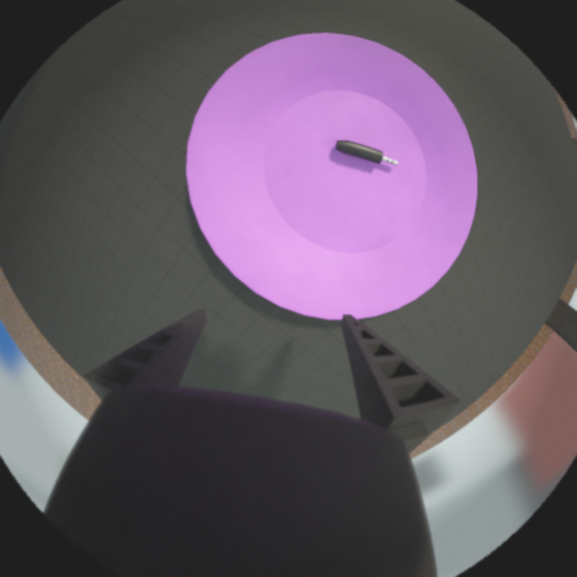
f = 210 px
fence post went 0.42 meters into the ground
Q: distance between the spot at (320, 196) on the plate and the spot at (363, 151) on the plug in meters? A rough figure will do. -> 0.04 meters
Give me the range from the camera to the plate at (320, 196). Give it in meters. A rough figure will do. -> 0.13 meters
